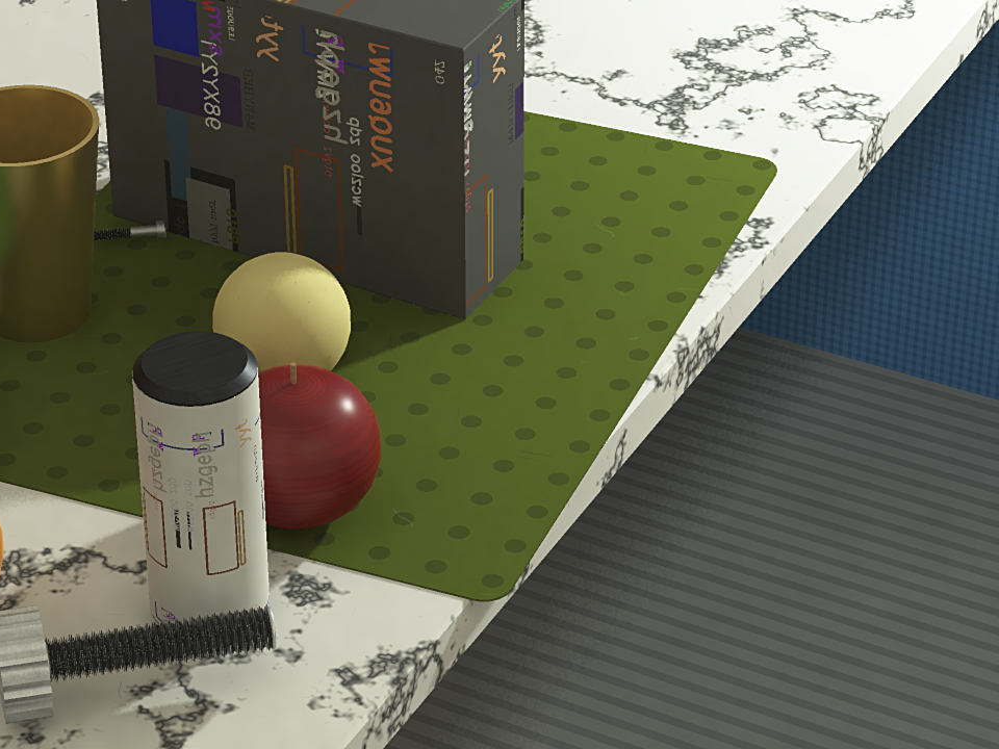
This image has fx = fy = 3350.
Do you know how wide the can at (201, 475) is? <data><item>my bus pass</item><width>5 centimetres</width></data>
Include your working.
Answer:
Distance: about 143.0 cm
Endpoints: (141, 480), (262, 471)
Apparent size = sqrt((262 - 141)^2 + (480 - 471)^2) = 121 px
Real size = distance * apparent size / focal length = 143.0 * 121 / 3350 = 5.2 cm
